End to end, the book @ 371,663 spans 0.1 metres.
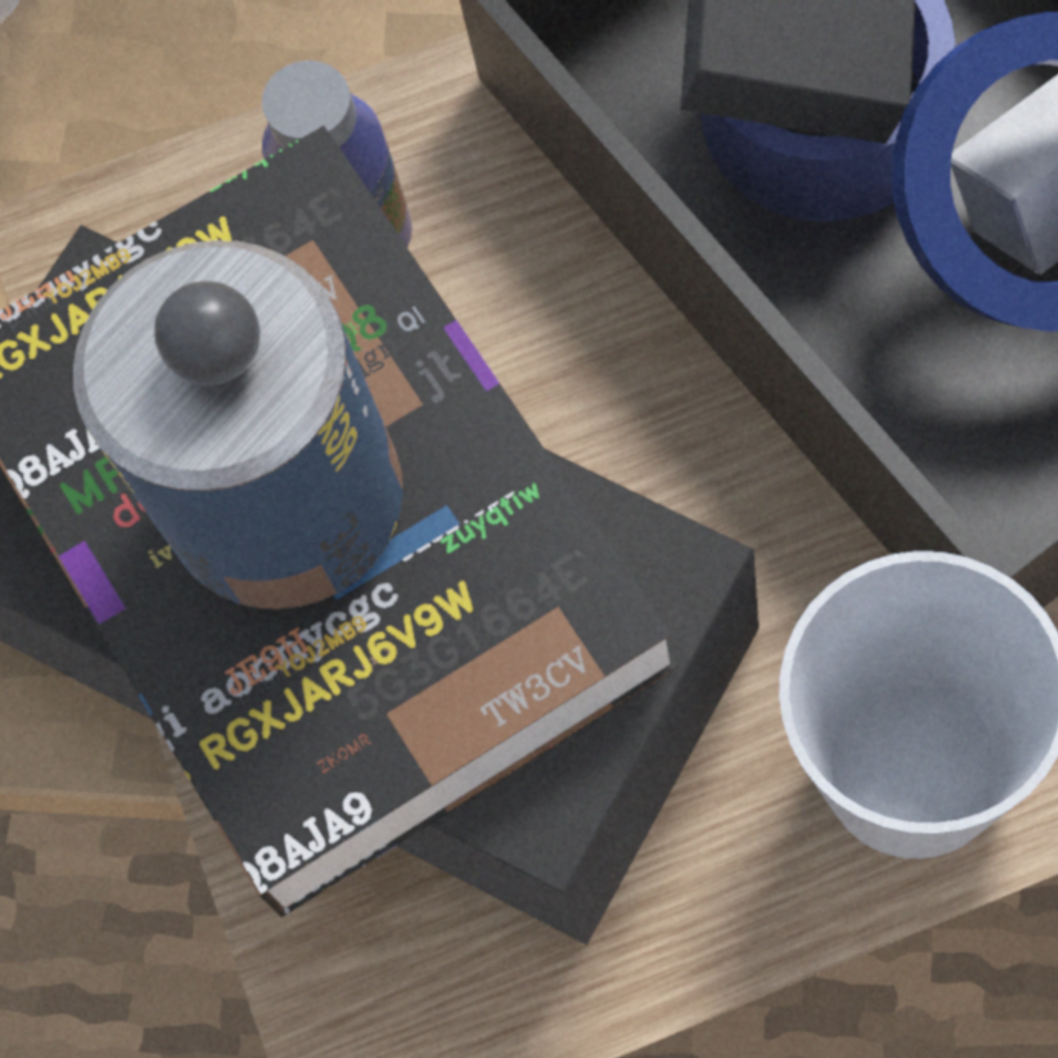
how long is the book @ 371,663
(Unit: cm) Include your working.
Physical size: about 10.0 cm (as stated)
So the length is 10.0 cm.
